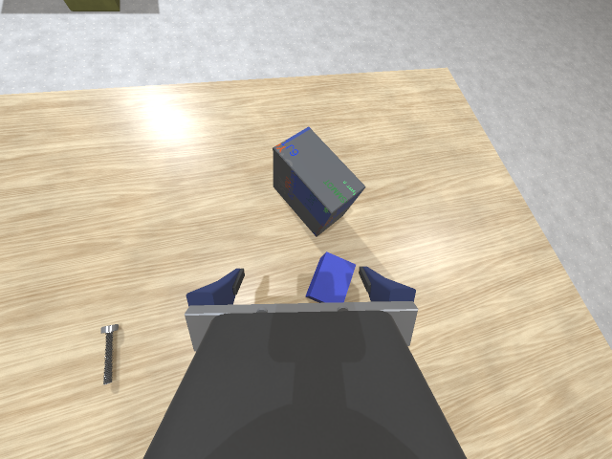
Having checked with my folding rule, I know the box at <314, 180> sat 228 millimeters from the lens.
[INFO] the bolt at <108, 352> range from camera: 222 millimeters
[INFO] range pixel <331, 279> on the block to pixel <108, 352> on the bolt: 238 millimeters
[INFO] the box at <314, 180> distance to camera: 228 millimeters
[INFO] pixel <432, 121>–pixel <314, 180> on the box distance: 314 millimeters
